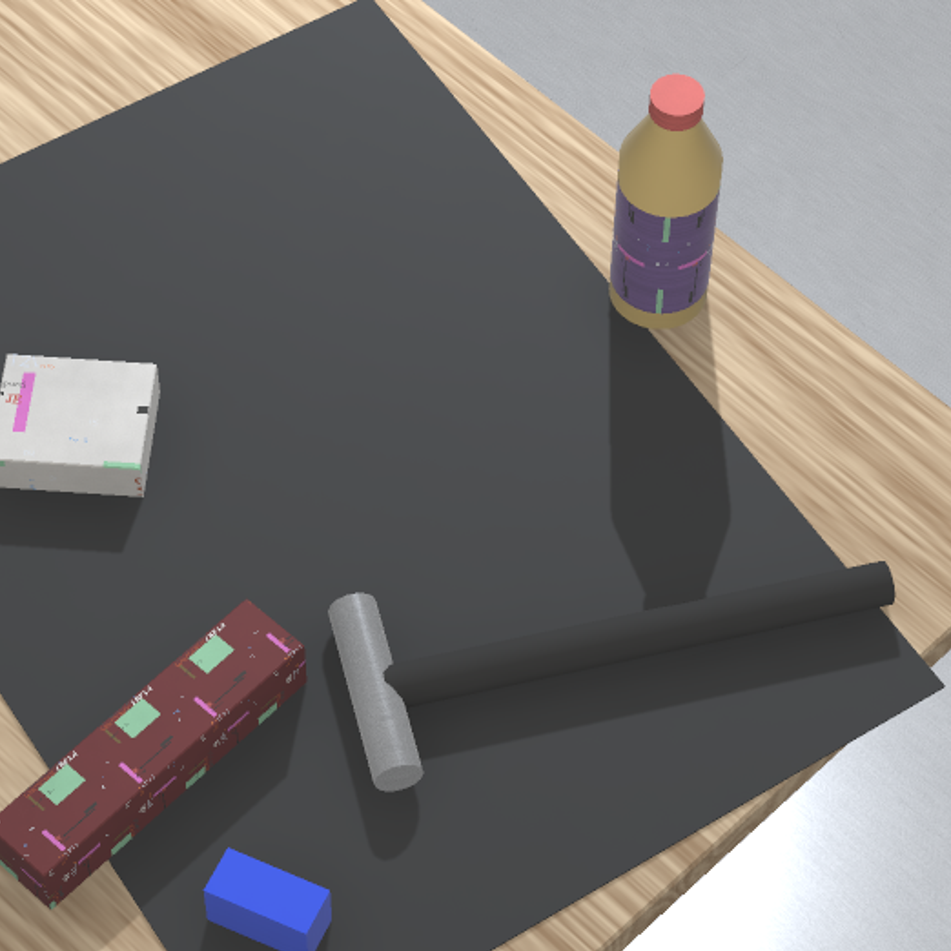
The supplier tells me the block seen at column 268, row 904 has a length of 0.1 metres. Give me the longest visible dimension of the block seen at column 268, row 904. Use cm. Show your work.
Real span ≈ 10.0 cm (given)
Answer: 10.0 cm
